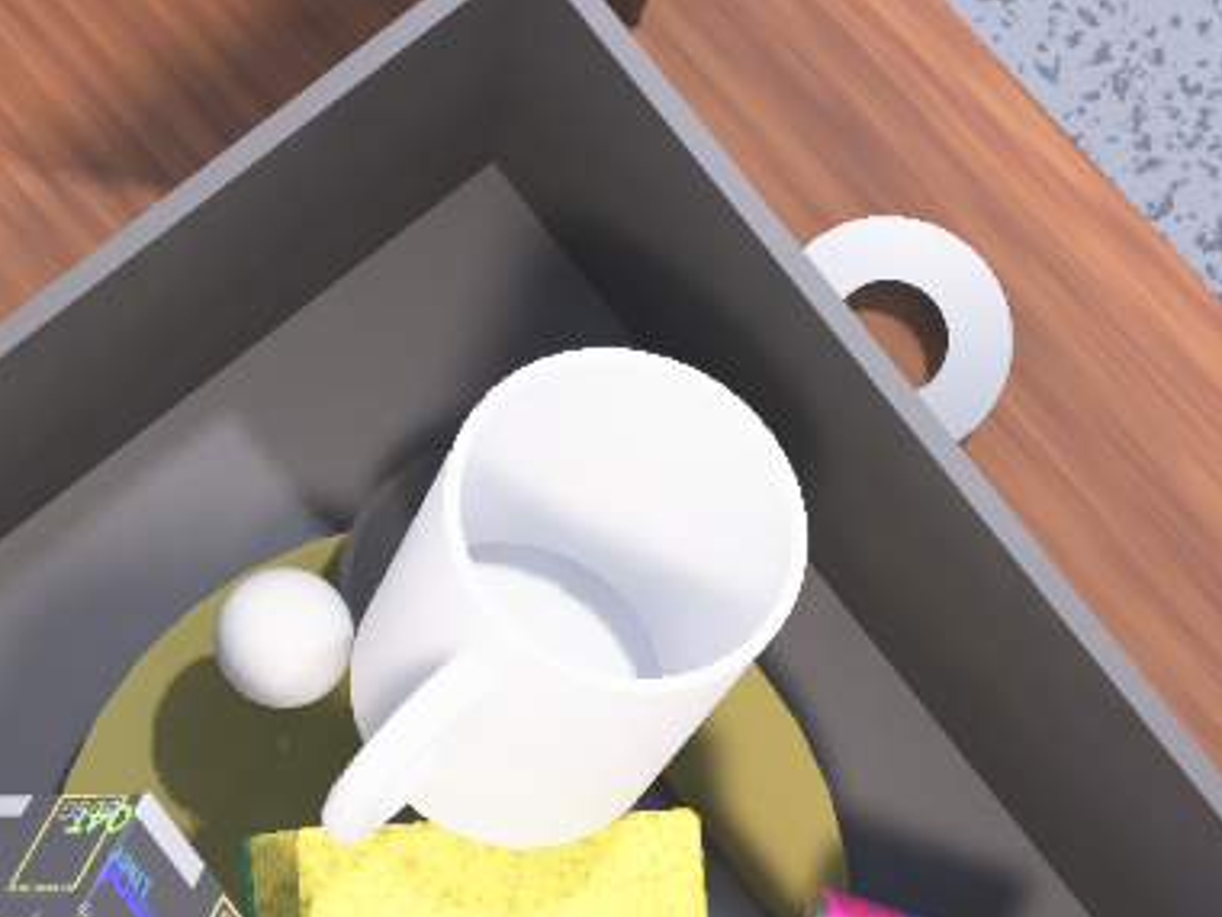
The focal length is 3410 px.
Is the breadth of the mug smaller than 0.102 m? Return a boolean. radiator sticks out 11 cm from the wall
true
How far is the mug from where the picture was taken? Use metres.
0.815 m
